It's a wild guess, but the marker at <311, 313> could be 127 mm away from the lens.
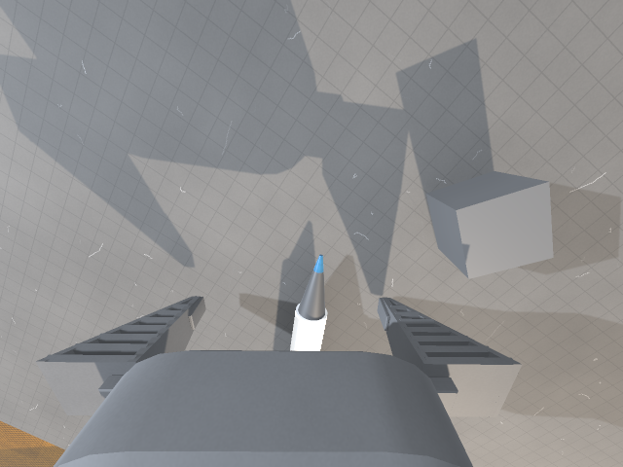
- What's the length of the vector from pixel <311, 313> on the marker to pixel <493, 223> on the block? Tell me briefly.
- Approximately 92 mm.
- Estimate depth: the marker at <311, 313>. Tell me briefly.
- About 132 mm.
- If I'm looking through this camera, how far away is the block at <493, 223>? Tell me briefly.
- About 92 mm from the camera.
